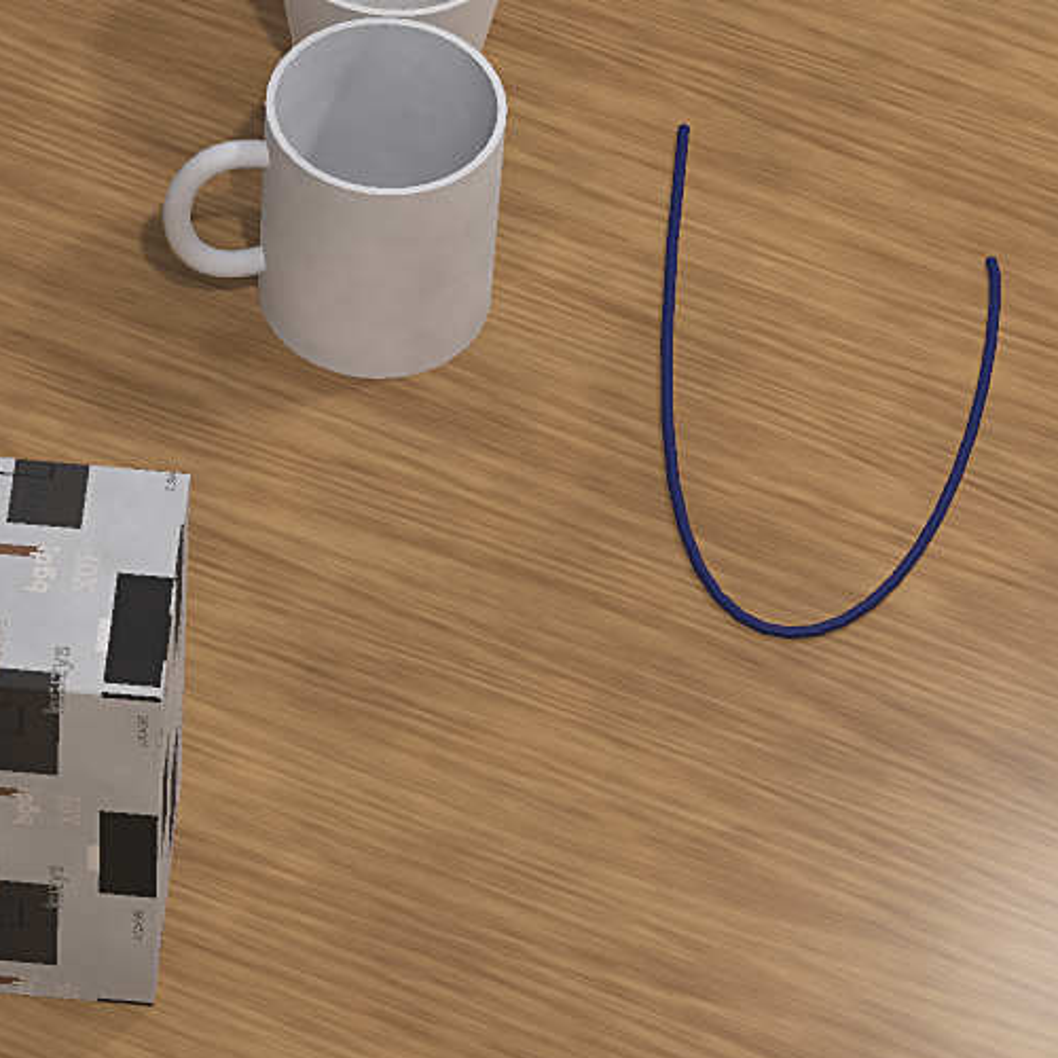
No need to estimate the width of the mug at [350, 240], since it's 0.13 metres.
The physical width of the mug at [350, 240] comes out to 0.13 metres.
